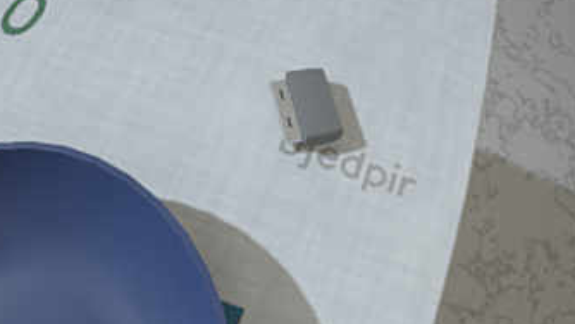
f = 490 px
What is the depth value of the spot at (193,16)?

About 23.9 centimetres.

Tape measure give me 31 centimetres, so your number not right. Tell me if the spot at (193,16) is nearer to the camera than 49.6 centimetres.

Yes.

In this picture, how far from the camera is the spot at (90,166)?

About 22.1 centimetres.

